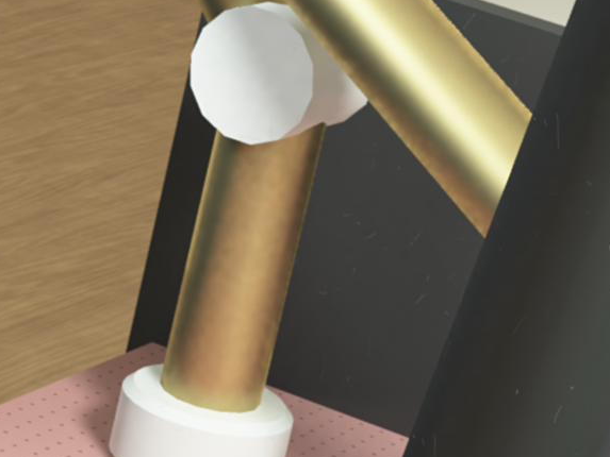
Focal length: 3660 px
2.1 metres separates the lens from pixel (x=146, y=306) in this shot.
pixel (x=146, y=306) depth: 2.1 metres
